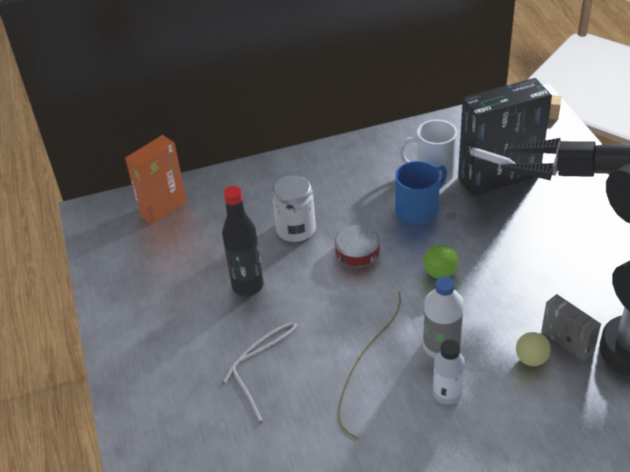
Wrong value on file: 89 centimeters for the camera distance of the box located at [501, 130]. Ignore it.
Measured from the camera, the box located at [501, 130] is 178 centimeters away.
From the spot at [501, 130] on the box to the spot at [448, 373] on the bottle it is 54 centimeters.
